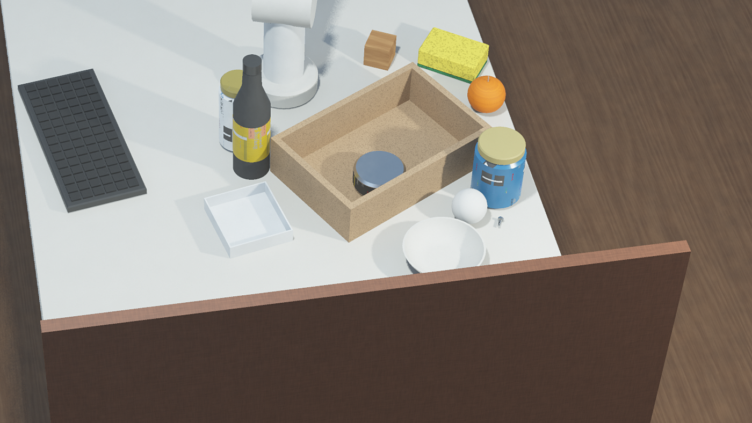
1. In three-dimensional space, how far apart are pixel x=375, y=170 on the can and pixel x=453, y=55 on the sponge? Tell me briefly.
It's about 0.31 metres.
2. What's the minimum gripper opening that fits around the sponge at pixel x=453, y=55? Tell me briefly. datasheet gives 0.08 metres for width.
I'll go with the given 0.08 metres.
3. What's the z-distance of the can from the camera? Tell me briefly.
The camera is 3.49 metres from the can.
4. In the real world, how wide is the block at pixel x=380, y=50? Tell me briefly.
0.06 metres wide.
